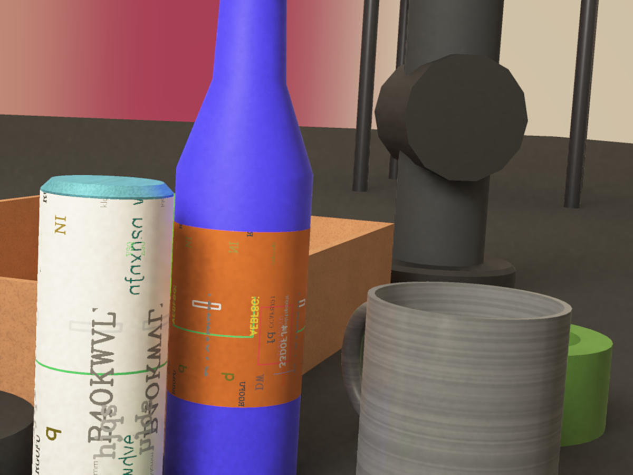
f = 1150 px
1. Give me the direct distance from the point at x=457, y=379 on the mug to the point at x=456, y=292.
3.4 inches
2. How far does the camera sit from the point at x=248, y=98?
19 inches
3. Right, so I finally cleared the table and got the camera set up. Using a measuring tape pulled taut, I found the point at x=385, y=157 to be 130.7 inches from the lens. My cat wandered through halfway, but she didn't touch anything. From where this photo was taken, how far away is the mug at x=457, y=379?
18.2 inches
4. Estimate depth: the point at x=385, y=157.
130.7 inches
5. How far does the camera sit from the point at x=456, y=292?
21.3 inches
